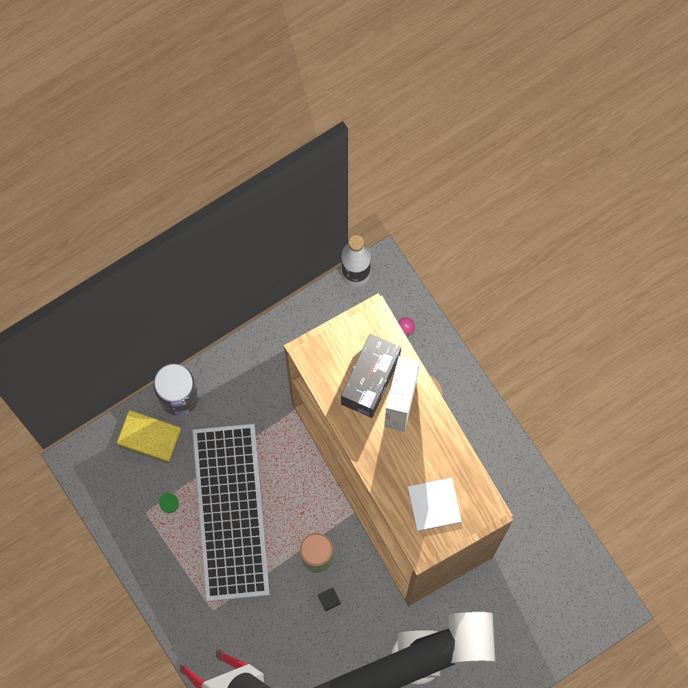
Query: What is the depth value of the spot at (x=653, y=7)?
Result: The distance from the camera to the spot at (x=653, y=7) is 5.1 m.
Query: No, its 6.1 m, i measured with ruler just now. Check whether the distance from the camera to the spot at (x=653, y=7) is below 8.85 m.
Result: yes
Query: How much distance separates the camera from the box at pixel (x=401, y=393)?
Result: The range from the camera to the box at pixel (x=401, y=393) is 4.1 m.
